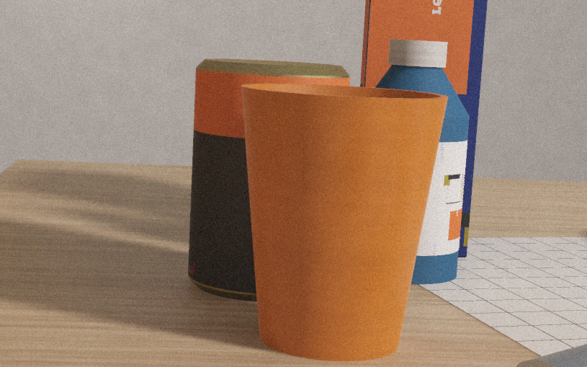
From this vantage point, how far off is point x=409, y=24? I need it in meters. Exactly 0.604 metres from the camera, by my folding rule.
I'll go with the given 0.604 metres.
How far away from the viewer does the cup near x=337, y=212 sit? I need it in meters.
Depth: 0.396 metres.
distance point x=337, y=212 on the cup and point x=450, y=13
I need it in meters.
I get 0.243 metres.
